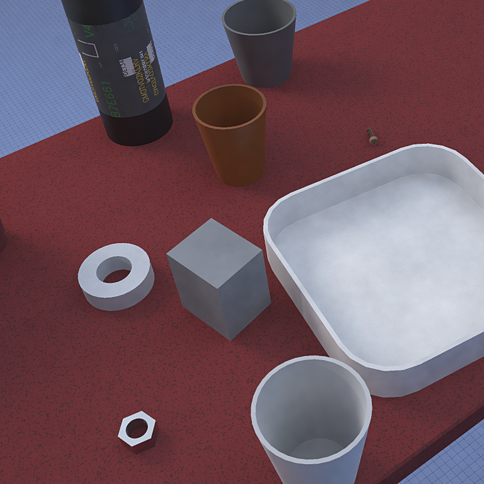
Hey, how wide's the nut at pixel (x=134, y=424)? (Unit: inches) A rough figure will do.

1 in

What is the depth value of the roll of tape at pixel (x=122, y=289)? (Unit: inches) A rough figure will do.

25 in

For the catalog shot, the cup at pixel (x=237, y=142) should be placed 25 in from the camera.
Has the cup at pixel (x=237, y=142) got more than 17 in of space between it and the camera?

yes

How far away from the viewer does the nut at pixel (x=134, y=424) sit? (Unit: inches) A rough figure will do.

22 in

